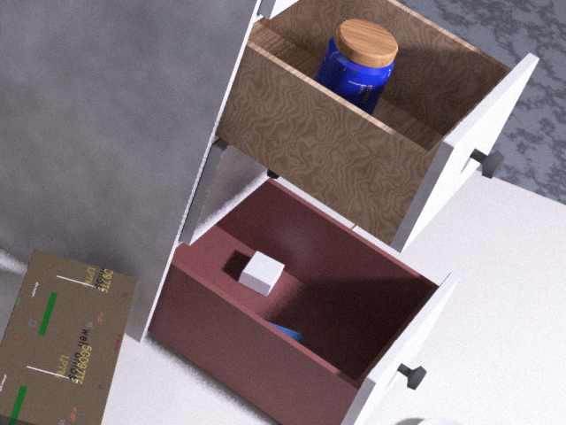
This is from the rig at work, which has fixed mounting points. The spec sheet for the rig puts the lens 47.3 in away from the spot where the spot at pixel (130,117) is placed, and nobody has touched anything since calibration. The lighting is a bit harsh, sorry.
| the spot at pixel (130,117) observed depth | 47.3 in |
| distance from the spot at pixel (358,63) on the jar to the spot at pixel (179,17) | 6.8 in |
